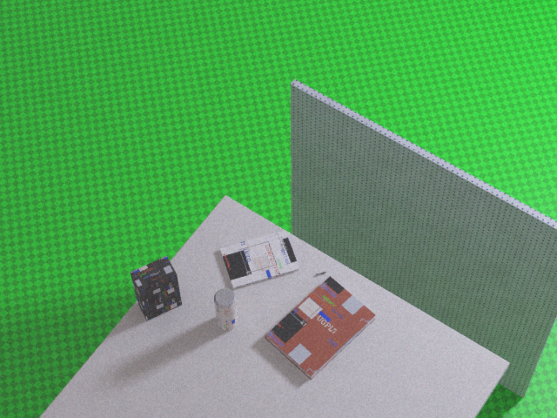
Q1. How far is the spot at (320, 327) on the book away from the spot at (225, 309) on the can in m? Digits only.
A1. 0.25

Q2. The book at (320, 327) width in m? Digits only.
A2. 0.16

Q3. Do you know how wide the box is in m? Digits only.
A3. 0.11

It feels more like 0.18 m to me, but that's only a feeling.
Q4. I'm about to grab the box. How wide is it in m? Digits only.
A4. 0.11

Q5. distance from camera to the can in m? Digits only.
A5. 3.01

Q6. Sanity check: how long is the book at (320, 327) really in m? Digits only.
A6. 0.23

